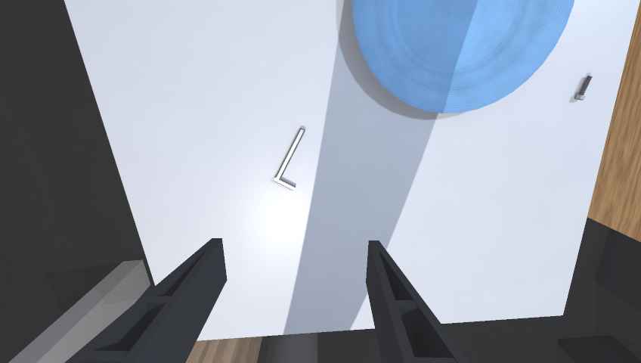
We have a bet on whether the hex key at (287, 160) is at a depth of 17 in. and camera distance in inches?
13 in
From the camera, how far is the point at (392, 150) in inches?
13.1 in
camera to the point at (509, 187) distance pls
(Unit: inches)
13.8 in
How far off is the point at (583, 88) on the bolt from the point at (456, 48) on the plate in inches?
6 in
